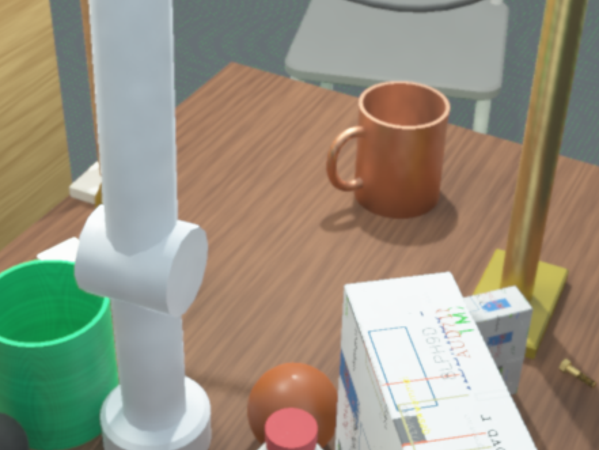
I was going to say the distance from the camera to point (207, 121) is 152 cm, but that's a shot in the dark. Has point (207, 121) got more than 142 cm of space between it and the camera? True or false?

false

